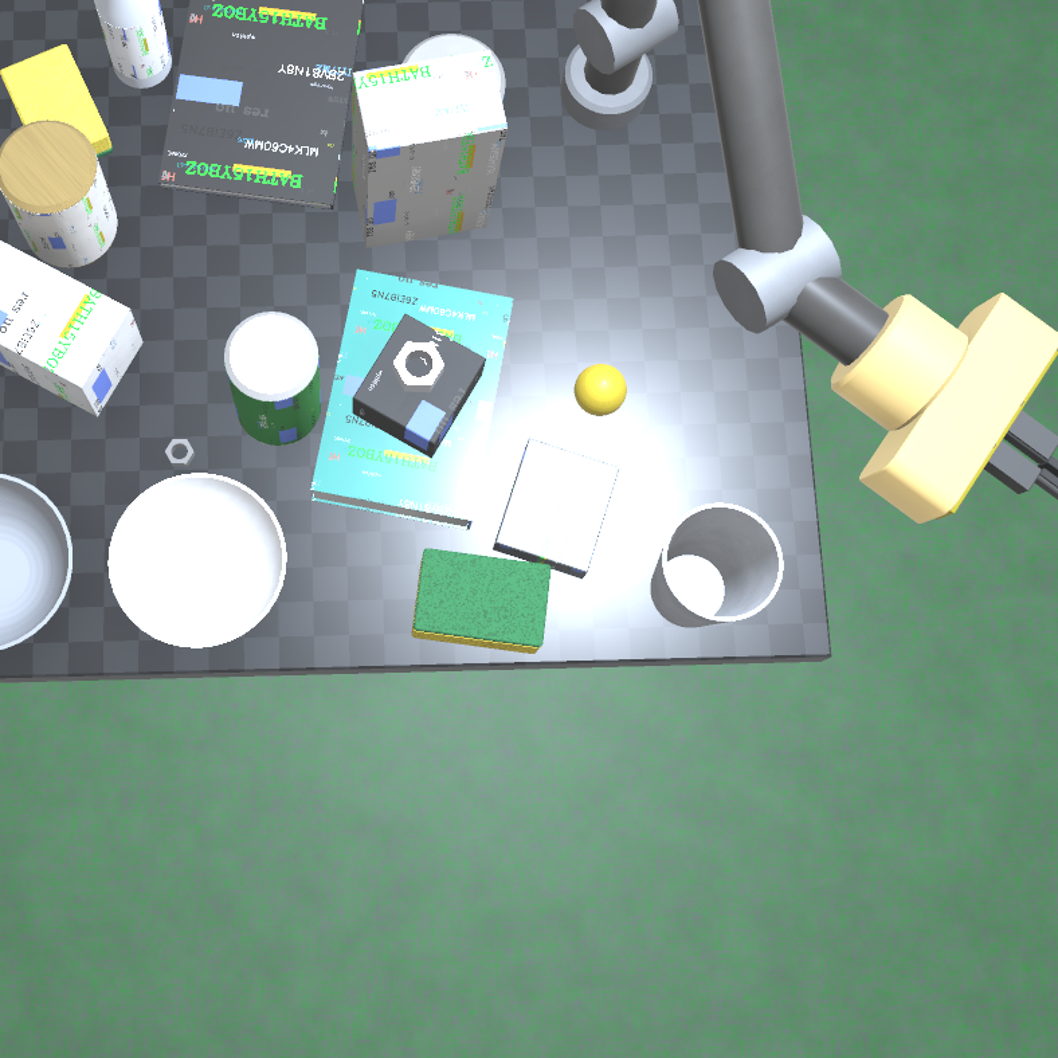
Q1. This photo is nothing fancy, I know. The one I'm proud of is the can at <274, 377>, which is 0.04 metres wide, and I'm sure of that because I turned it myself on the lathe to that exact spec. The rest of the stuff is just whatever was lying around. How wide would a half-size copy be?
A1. 0.02 metres.

